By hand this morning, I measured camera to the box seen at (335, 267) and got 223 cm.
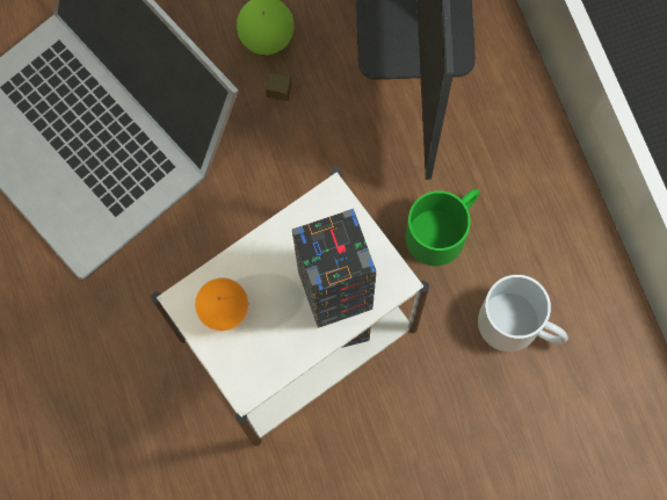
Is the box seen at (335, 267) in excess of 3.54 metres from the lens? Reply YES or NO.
NO.

